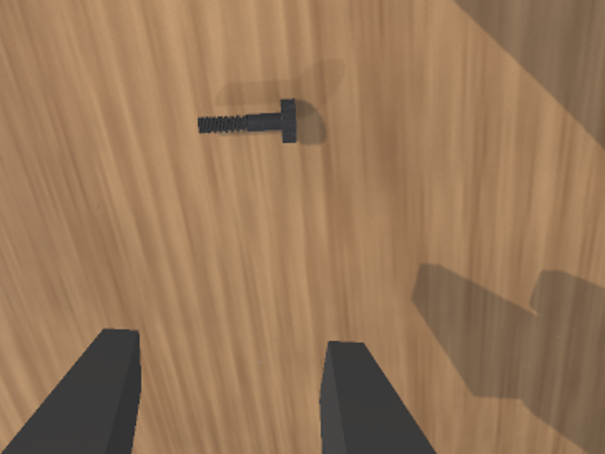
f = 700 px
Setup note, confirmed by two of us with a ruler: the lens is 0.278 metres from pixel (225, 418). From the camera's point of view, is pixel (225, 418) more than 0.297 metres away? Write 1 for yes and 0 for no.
0
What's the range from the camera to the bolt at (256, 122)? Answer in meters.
It's 0.193 metres away.
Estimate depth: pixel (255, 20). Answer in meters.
The camera is 0.185 metres from pixel (255, 20).
